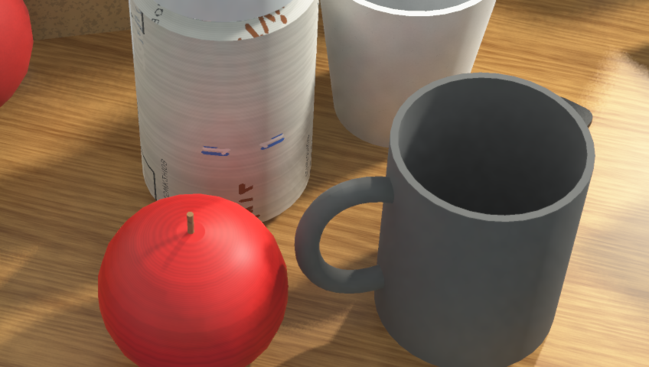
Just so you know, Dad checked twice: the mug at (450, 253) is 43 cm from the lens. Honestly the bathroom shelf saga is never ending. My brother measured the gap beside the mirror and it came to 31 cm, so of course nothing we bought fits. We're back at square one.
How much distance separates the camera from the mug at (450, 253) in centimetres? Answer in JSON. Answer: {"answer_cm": 43}
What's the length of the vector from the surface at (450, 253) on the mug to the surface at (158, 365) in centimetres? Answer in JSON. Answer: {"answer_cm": 10}
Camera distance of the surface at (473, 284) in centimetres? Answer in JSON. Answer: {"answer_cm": 44}
